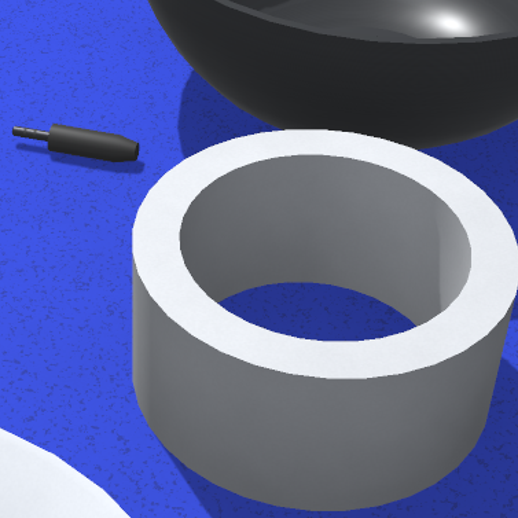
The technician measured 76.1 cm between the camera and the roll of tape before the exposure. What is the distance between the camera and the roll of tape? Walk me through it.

Distance from the camera = 76.1 cm (your figure)
So the depth is 76.1 cm.
